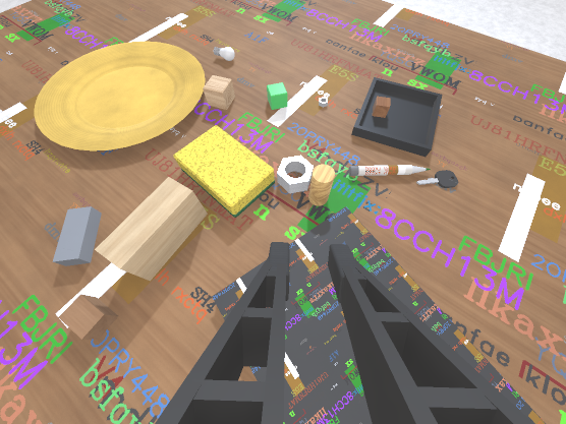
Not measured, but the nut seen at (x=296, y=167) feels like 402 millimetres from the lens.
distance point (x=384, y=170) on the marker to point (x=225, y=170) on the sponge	189 millimetres
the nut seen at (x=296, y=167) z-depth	303 millimetres
